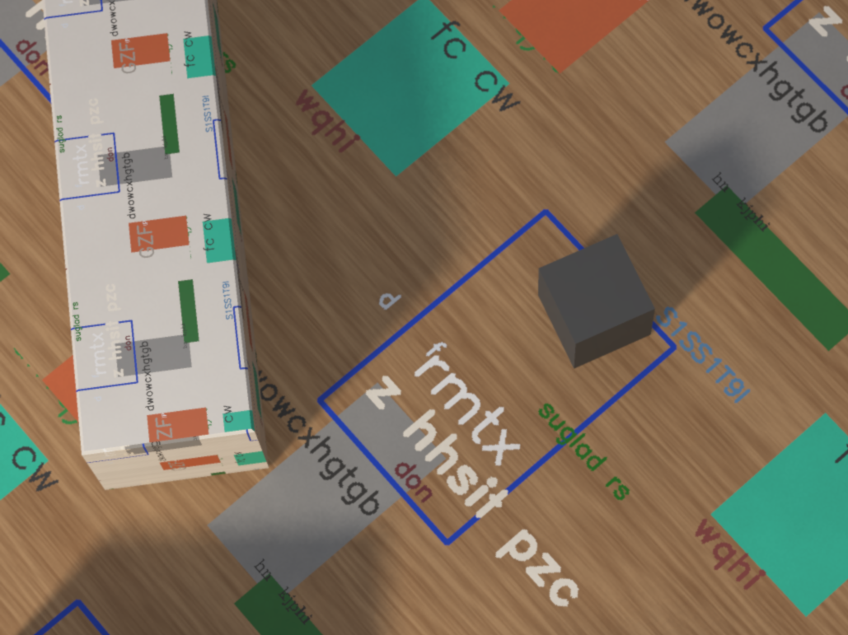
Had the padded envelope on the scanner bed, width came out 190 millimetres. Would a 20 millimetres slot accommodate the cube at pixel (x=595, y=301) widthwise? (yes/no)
No
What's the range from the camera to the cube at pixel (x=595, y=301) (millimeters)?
715 millimetres
